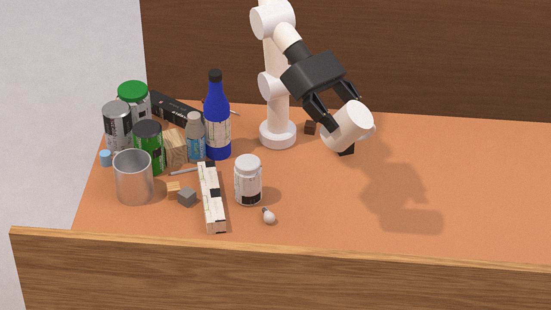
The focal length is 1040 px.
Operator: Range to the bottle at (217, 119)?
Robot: 2.33 m.
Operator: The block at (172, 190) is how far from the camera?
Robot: 2.3 m.
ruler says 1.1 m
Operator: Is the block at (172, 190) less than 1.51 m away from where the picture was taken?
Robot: Yep.
